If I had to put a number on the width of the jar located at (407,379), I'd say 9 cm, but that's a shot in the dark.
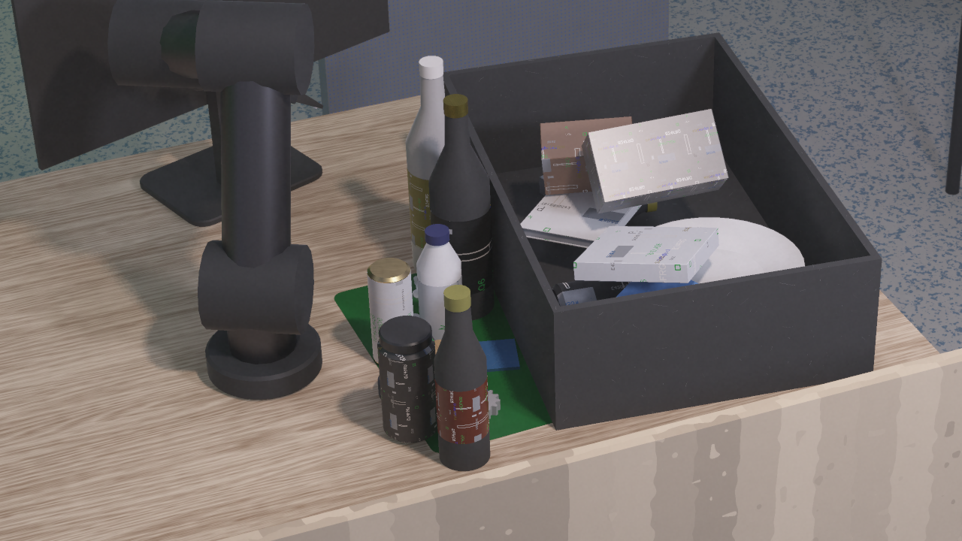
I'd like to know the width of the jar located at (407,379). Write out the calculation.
Depth ≈ 261.3 cm
Opposite edges: (379, 381), (433, 377)
Size in the image = √((433 - 379)² + (381 - 377)²) = 54 px
Focal length ≈ 2250 px
True size = depth × size in the image / focal length = 261.3 × 54 / 2250 = 6.3 cm
